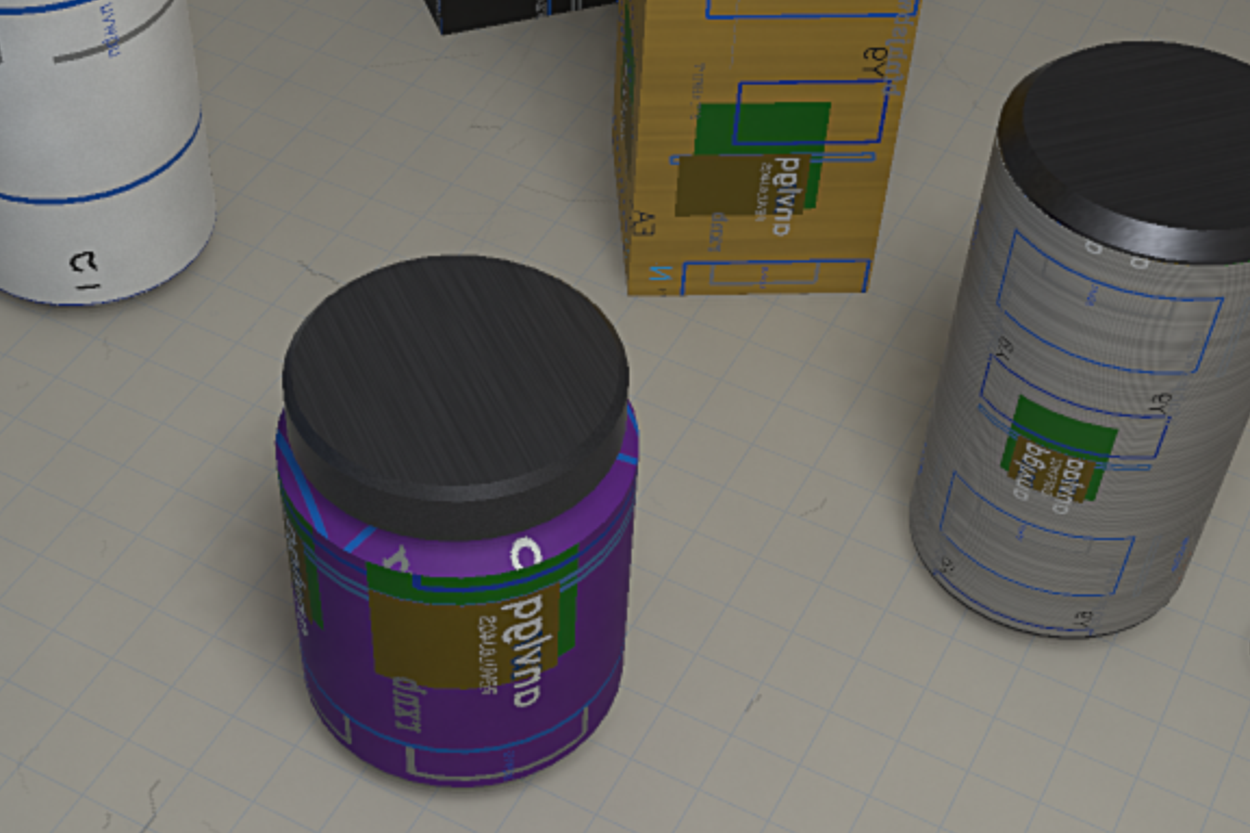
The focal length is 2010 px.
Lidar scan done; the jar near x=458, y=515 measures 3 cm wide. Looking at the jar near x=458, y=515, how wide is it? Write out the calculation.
True size = 3.0 cm (given)
So the width is 3.0 cm.
